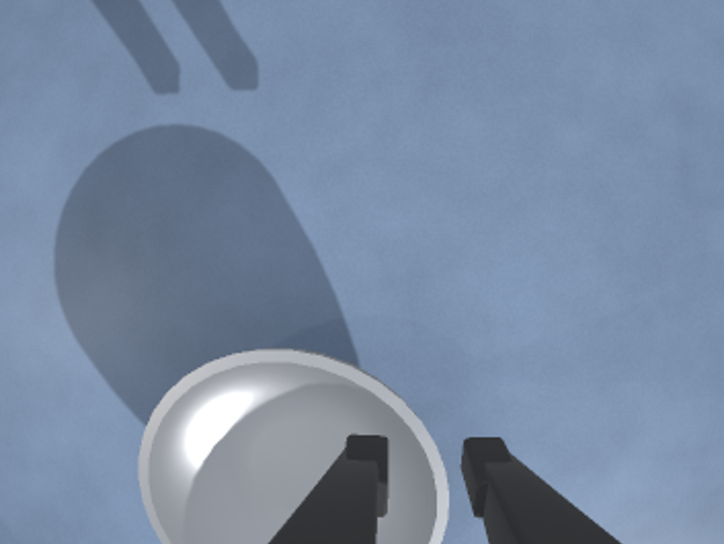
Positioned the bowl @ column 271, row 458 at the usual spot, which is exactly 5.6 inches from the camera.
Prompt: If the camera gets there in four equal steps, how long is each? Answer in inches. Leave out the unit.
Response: 1.4

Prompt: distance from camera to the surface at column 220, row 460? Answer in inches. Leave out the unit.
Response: 5.6

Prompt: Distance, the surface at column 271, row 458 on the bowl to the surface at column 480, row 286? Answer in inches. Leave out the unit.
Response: 3.1

